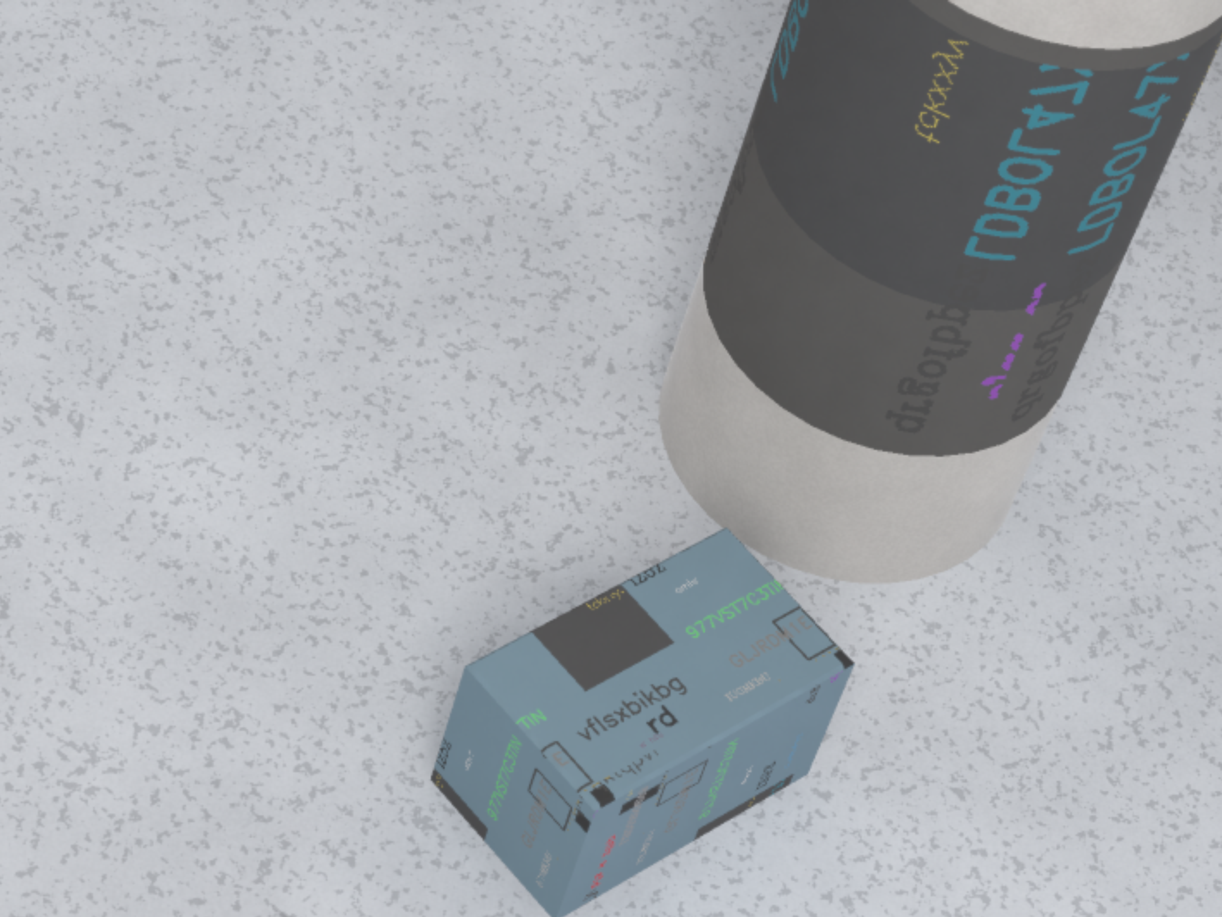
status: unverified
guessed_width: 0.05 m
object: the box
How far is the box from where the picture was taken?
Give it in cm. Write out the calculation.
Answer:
Actual span ≈ 5.1 cm
Edges: (576, 607), (707, 832)
Apparent span = sqrt((707 - 576)^2 + (832 - 607)^2) = 260 px
Focal length ≈ 4160 px
Depth = focal length * actual span / apparent span = 4160 * 5.1 / 260 = 81.6 cm
